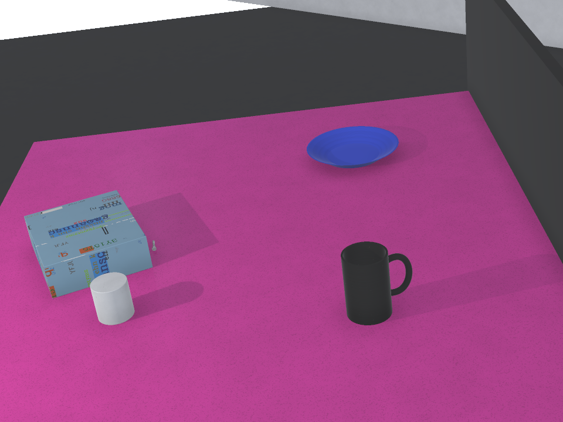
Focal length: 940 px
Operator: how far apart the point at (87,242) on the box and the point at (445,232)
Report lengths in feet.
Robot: 2
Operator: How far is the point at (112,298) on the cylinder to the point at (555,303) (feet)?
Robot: 2
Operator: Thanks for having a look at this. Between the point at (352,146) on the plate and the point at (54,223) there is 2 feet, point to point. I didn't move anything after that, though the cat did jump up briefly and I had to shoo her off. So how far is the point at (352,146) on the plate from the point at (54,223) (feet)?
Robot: 2
